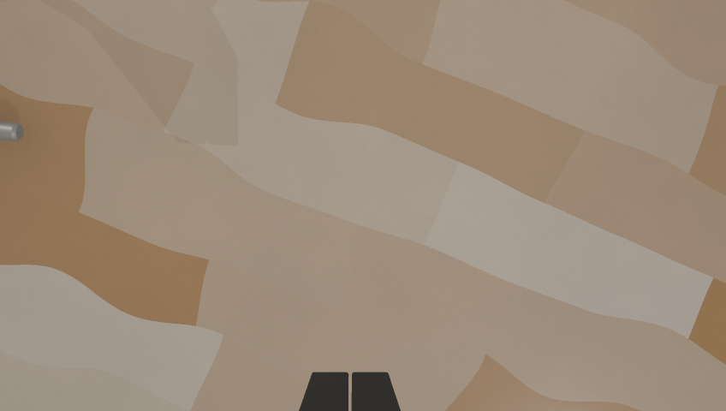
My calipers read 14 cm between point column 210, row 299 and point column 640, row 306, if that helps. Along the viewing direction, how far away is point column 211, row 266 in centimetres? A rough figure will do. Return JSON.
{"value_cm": 19}

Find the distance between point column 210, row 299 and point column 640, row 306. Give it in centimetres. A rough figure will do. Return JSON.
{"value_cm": 14}

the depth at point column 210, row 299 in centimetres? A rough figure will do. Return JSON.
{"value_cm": 19}

